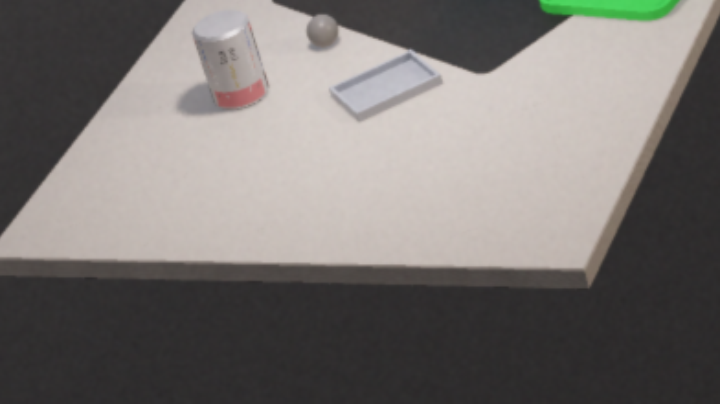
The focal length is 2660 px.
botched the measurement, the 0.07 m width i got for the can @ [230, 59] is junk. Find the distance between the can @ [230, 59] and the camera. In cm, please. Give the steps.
Actual size ≈ 7.2 cm
Edges: (204, 68), (258, 51)
Size in the image = sqrt((258 - 204)^2 + (68 - 51)^2) = 57 px
Distance from the camera = focal length * actual size / size in the image = 2660 * 7.2 / 57 = 336.0 cm
